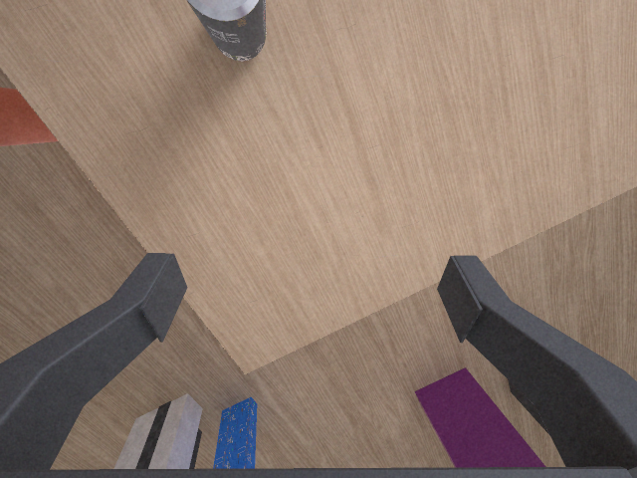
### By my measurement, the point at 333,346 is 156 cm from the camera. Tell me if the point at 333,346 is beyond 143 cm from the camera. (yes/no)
Yes.

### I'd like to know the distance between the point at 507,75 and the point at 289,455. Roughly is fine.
I get 218 cm.

